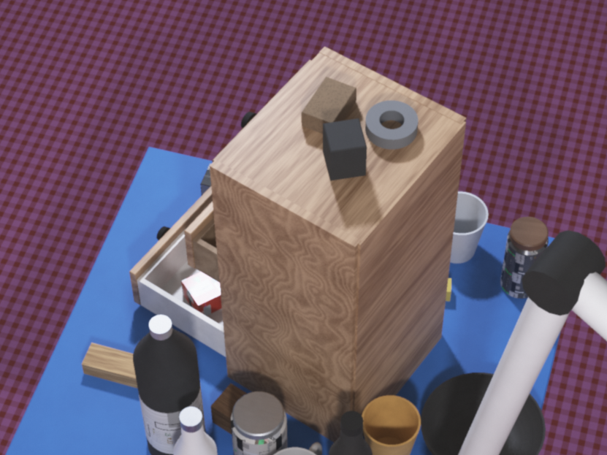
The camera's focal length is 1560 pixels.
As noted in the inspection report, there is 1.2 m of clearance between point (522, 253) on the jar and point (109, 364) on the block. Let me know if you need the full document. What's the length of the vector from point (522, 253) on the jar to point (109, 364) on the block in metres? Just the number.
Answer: 1.2
